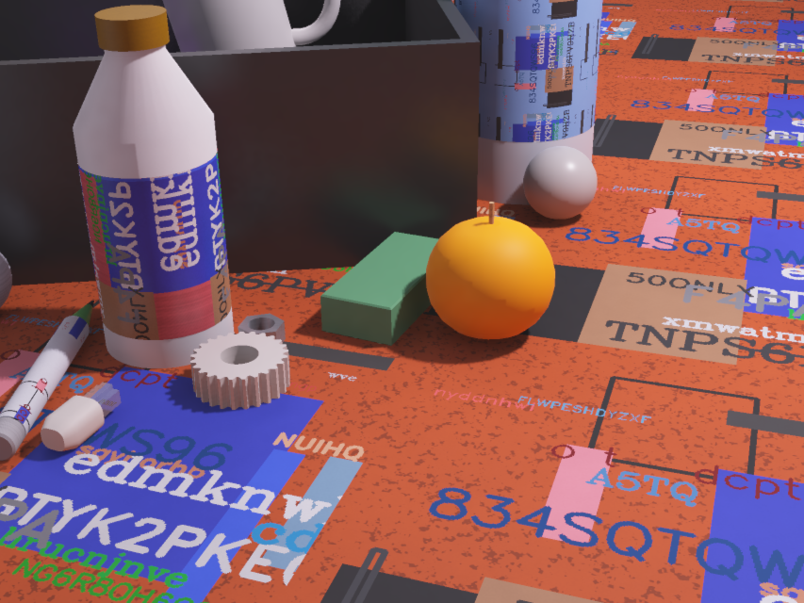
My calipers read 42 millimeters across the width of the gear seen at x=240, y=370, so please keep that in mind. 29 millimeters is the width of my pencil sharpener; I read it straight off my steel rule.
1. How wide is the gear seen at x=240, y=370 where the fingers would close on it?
42 millimeters
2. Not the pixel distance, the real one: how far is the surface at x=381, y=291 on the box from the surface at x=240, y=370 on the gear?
roughly 88 millimeters
